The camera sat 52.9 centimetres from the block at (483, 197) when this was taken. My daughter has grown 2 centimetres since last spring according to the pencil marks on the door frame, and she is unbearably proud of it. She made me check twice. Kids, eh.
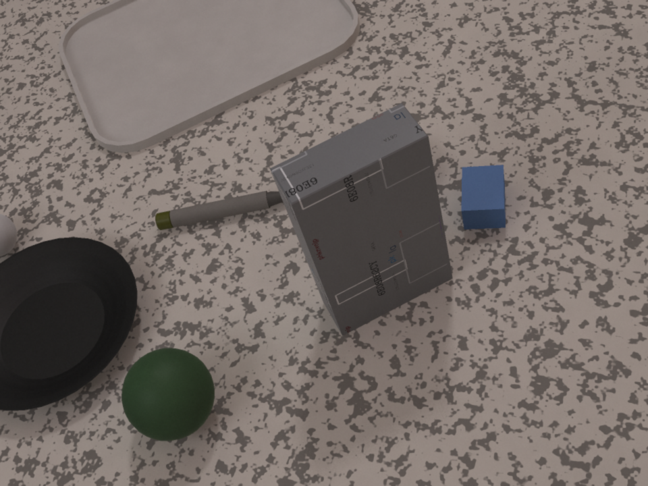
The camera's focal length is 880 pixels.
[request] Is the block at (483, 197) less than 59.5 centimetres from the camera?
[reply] yes
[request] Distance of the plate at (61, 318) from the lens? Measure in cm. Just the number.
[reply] 56.3
